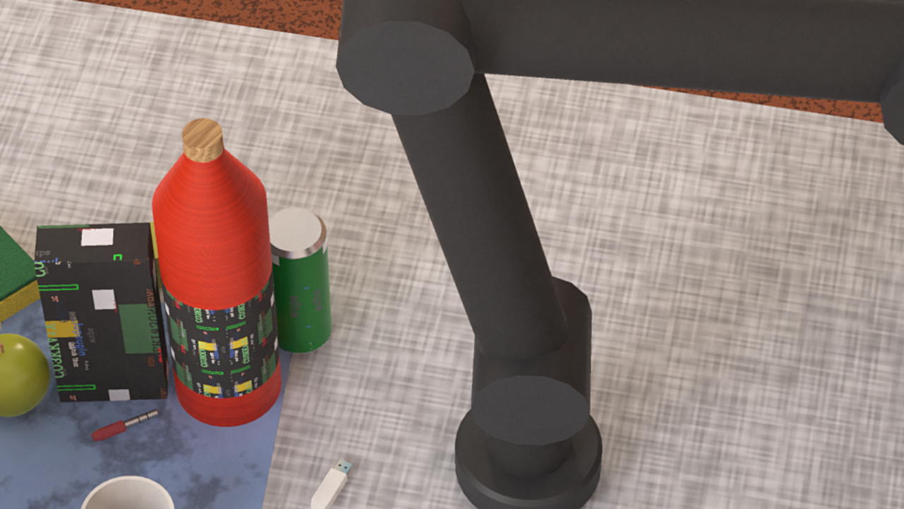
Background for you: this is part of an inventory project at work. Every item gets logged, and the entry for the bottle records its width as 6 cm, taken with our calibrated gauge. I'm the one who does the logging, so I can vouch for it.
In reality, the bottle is 6 cm wide.
